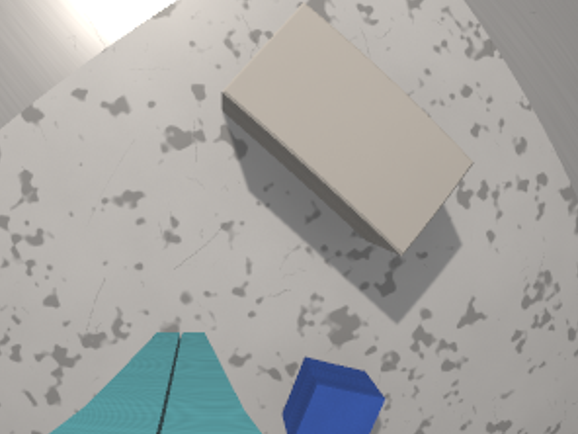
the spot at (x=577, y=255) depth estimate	20.1 centimeters
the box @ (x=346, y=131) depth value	13.9 centimeters
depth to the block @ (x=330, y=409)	15.9 centimeters
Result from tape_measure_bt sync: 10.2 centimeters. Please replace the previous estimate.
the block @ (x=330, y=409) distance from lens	10.2 centimeters
